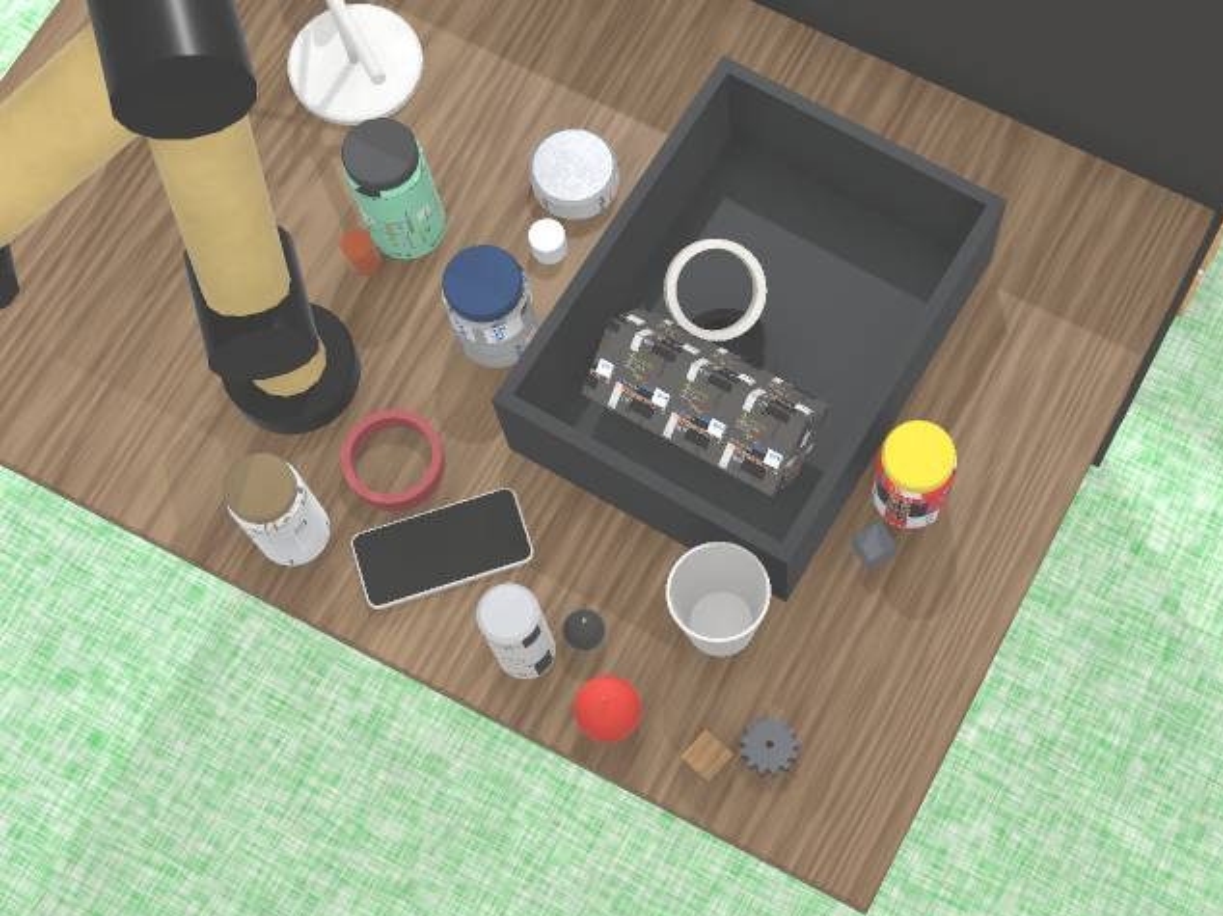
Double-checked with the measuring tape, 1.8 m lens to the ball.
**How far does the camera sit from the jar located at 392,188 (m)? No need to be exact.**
1.8

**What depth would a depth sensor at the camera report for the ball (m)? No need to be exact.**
1.8

